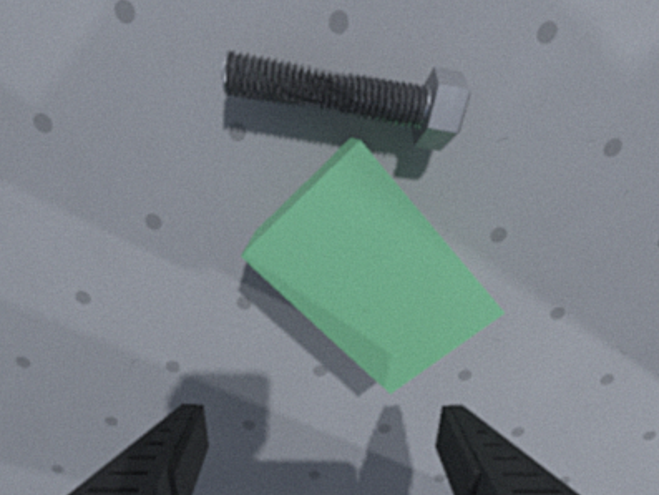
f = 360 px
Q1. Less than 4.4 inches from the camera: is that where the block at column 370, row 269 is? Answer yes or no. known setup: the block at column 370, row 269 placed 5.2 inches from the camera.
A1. No.

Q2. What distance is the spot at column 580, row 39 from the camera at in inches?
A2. 5.7 inches.

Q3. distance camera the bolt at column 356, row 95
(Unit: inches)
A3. 5.1 inches.

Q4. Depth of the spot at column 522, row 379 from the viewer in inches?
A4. 7.5 inches.

